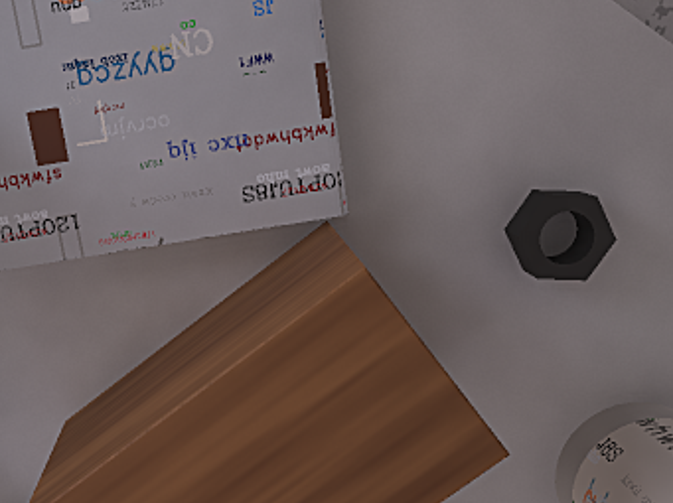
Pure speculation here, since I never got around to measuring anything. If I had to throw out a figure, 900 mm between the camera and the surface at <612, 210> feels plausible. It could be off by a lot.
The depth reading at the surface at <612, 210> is 301 mm.
